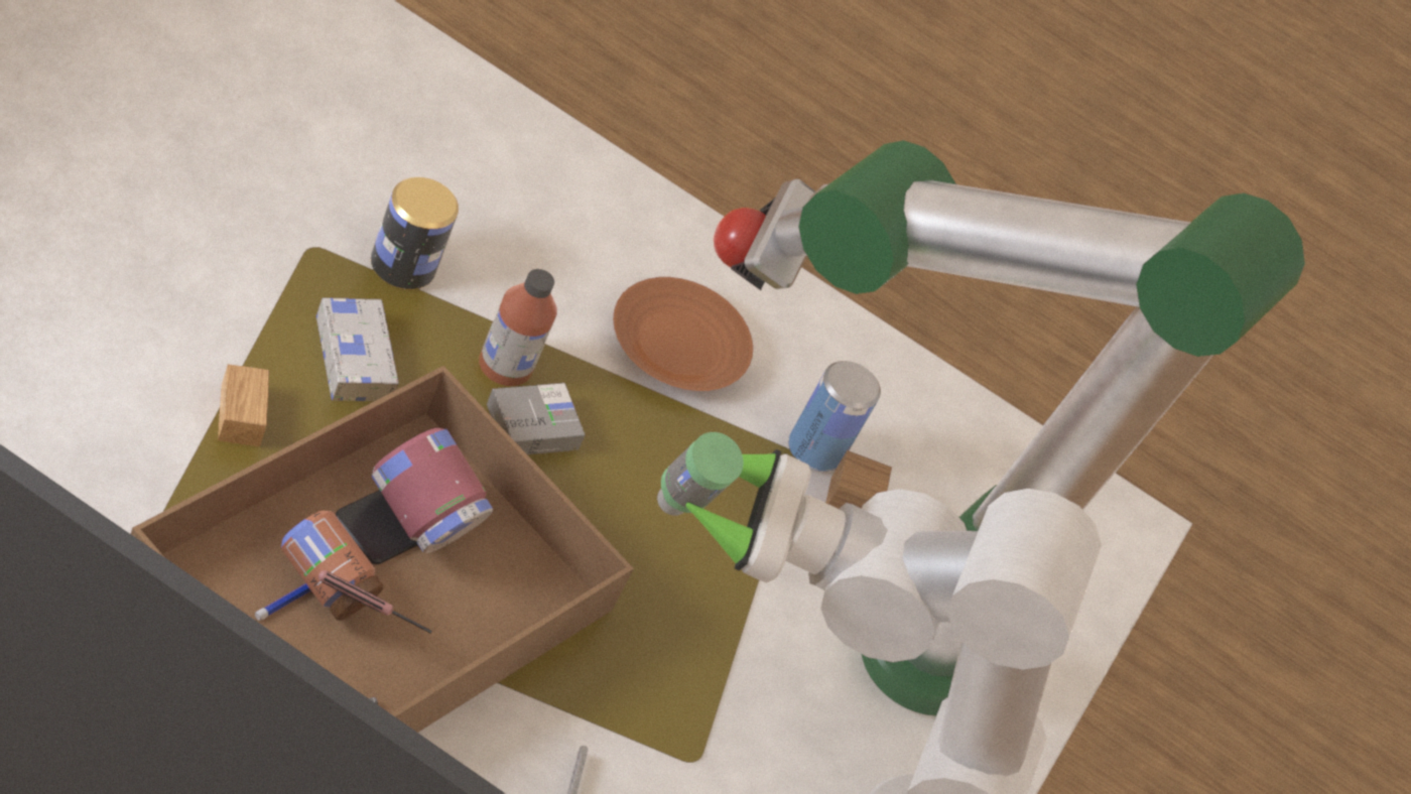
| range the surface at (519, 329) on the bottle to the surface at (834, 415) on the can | 0.35 m |
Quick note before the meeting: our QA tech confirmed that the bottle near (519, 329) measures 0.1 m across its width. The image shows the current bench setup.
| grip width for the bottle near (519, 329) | 0.1 m |
